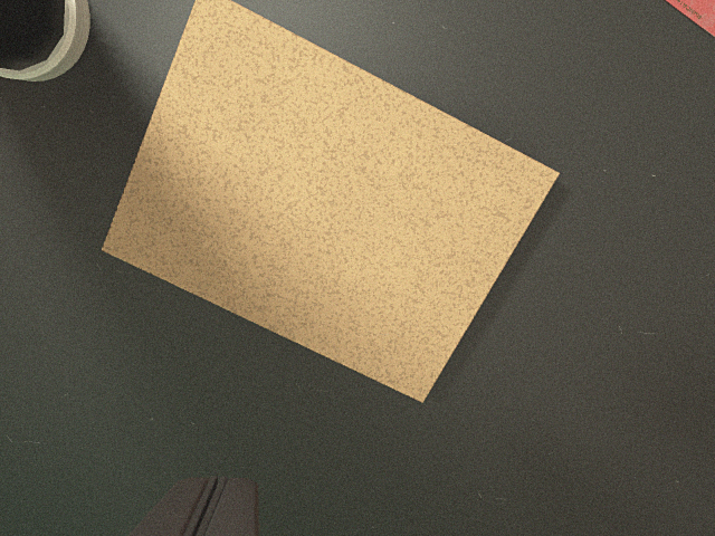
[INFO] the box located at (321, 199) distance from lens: 33.8 centimeters
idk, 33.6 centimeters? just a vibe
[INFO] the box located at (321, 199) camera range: 33.8 centimeters
